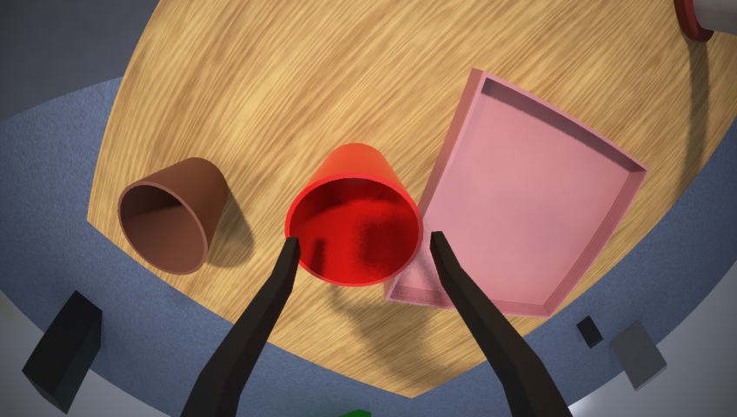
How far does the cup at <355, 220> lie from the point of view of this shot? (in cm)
25.5

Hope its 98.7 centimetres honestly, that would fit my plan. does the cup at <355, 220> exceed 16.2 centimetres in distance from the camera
yes

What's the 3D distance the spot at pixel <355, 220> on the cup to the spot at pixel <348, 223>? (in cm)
0.8

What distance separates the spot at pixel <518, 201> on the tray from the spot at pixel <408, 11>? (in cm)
20.1

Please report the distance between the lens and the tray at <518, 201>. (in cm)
27.5

